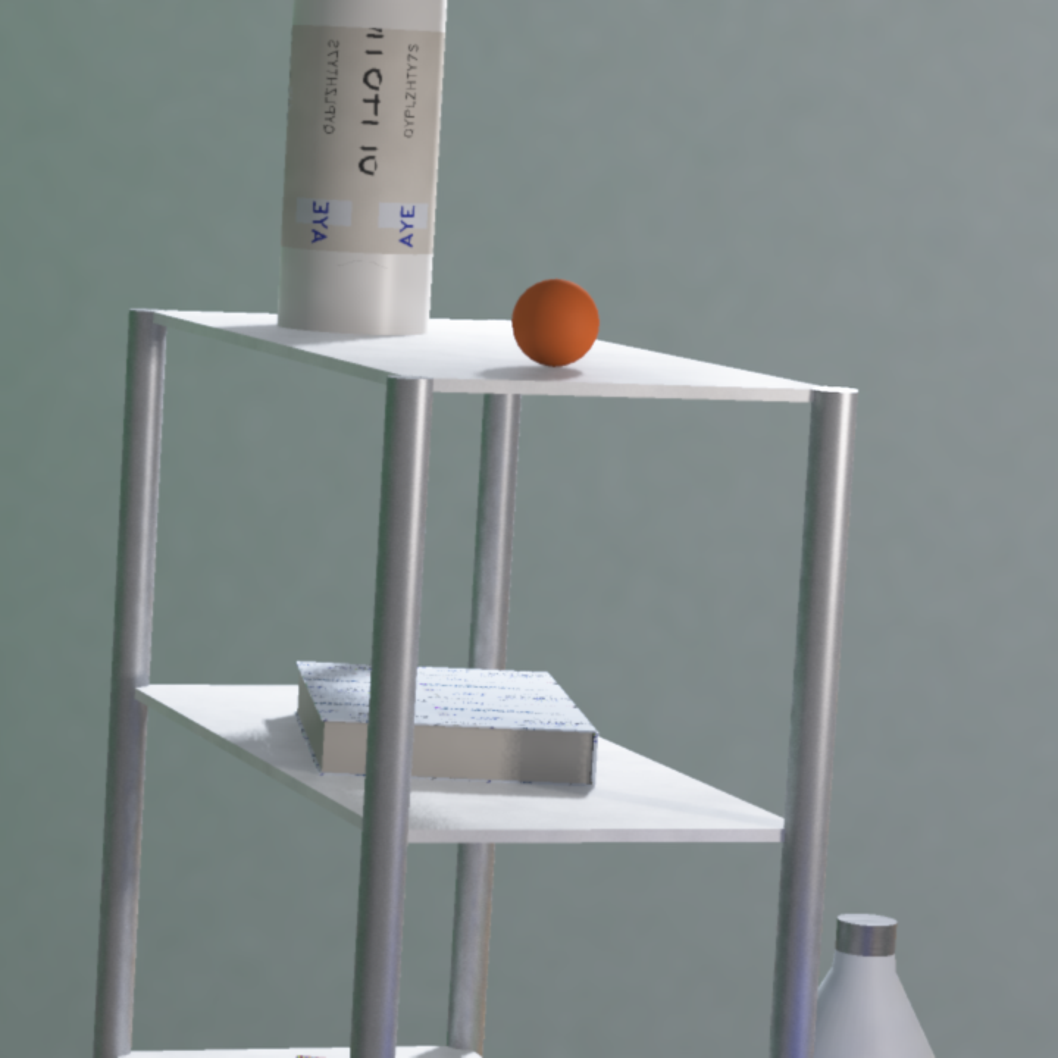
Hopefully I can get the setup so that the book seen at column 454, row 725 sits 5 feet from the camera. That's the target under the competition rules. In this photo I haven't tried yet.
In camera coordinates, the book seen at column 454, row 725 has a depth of 7 feet.
